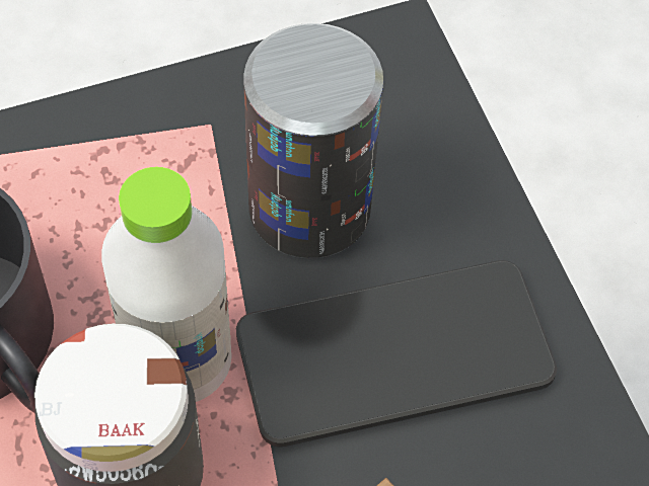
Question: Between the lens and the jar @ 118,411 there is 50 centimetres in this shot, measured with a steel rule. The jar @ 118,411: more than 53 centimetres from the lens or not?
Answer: No.

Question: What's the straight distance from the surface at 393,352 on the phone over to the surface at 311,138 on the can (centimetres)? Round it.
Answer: 11 centimetres

